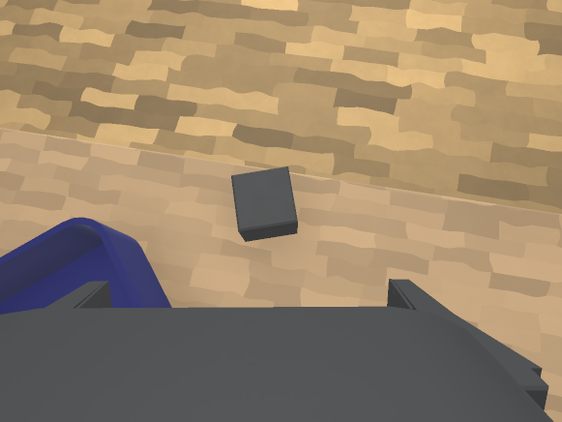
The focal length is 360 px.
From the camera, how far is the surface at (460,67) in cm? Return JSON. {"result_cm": 106.1}
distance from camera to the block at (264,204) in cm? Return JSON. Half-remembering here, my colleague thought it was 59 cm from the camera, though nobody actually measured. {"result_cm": 27.1}
